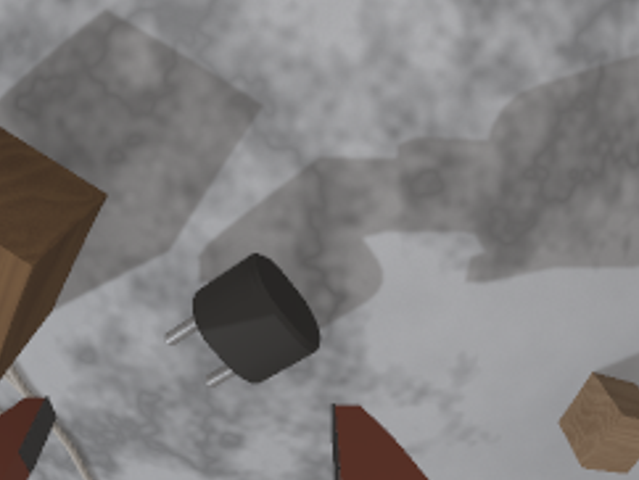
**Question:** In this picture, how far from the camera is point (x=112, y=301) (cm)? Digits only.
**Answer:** 15.6

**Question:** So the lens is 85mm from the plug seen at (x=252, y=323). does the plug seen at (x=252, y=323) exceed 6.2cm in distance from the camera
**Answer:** Yes

